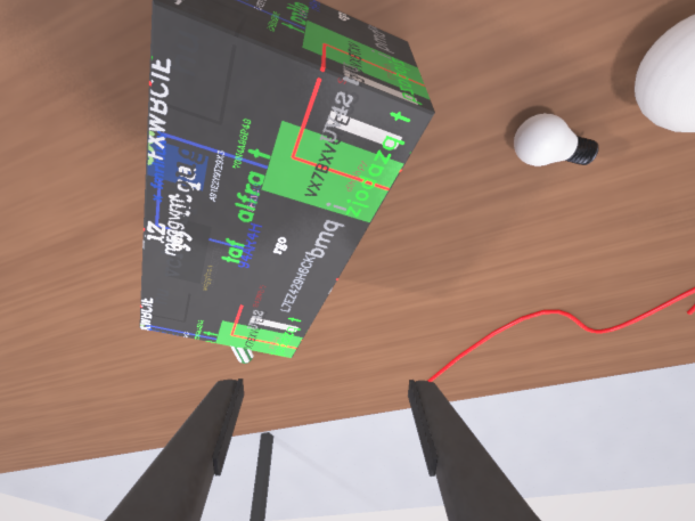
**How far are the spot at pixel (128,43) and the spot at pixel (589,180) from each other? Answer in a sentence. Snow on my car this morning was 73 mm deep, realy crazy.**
Measured in 3D, the distance from the spot at pixel (128,43) to the spot at pixel (589,180) is 231 mm.

